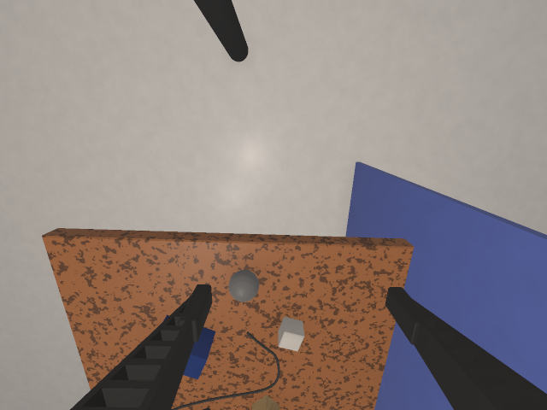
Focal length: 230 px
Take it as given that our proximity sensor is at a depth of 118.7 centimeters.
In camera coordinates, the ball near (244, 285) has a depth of 30.4 centimeters.
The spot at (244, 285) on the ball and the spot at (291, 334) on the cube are 11.1 centimeters apart.
